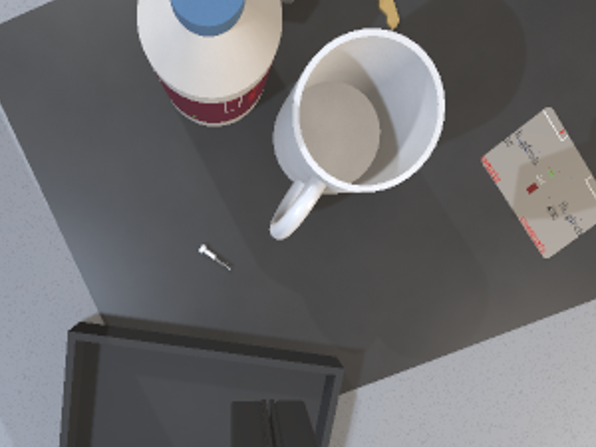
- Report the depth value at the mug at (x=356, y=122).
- 14.1 inches.
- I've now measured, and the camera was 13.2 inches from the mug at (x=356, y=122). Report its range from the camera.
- 13.2 inches.
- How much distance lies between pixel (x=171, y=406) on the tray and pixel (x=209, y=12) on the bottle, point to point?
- 9.4 inches.
